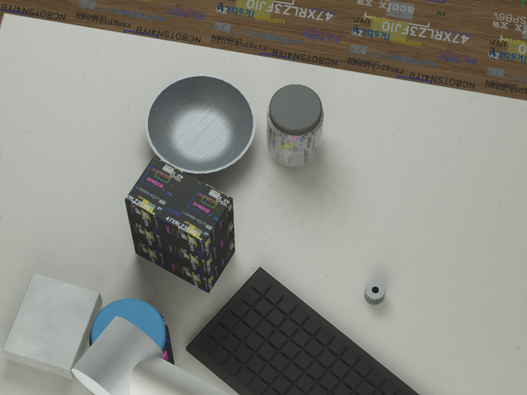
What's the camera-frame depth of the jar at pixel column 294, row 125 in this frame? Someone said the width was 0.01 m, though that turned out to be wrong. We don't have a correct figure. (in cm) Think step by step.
Actual size ≈ 6.5 cm
Edge pixels: (267, 125), (323, 125)
Apparent size = 323 − 267 = 56 px
Focal length ≈ 1590 px
Depth = focal length × actual size ÷ apparent size = 1590 × 6.5 ÷ 56 = 184.6 cm
